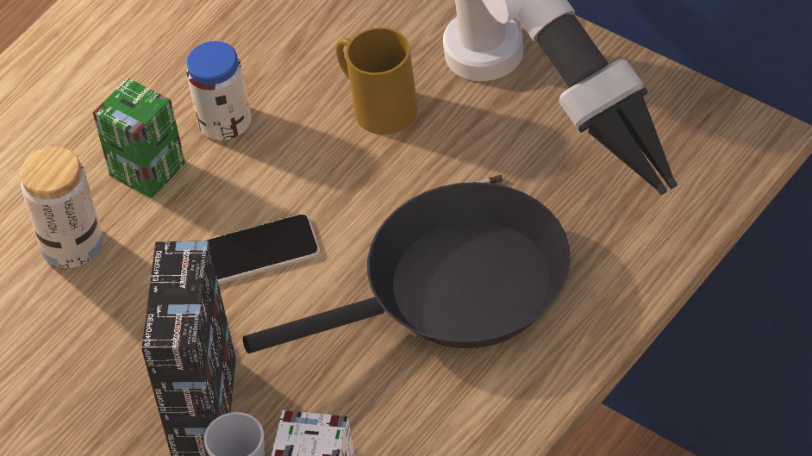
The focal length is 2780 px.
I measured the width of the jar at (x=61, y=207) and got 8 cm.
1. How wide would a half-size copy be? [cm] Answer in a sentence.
That would be 4 cm.
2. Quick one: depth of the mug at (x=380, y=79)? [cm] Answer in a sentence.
It's 355 cm away.
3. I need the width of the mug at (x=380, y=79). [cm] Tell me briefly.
8 cm wide.
